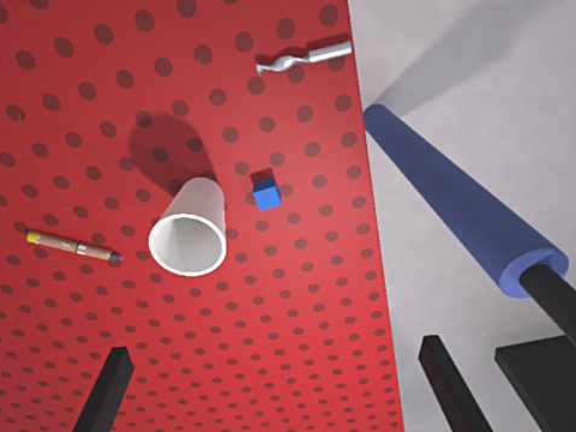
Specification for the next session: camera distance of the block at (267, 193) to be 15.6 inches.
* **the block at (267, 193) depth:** 15.3 inches.
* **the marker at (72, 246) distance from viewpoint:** 16.5 inches.
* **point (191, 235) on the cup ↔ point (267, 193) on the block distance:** 3.8 inches.
